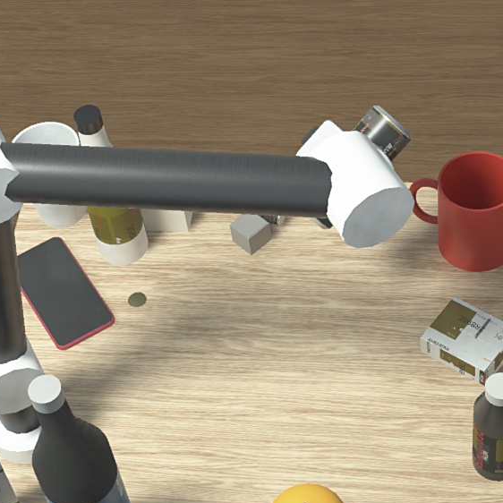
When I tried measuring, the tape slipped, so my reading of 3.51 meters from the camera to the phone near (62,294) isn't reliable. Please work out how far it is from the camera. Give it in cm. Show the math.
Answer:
Real size ≈ 7.6 cm
Endpoints: (33, 310), (86, 276)
Size in the image = sqrt((86 - 33)^2 + (310 - 276)^2) = 63 px
Focal length ≈ 1440 px
Distance = focal length * real size / size in the image = 1440 * 7.6 / 63 = 173.7 cm
